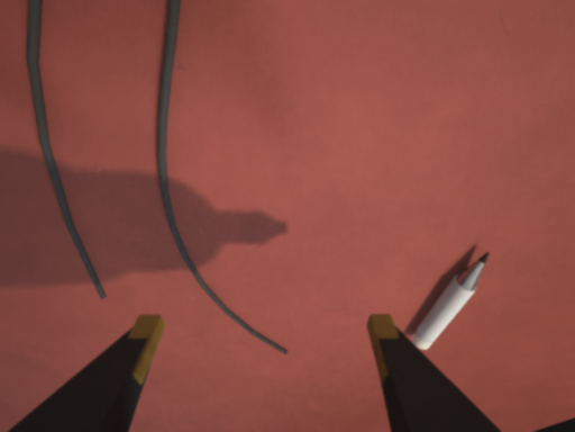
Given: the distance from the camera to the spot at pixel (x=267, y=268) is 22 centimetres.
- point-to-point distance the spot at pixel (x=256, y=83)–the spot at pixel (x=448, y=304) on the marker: 21.9 centimetres
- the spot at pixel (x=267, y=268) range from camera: 22 centimetres
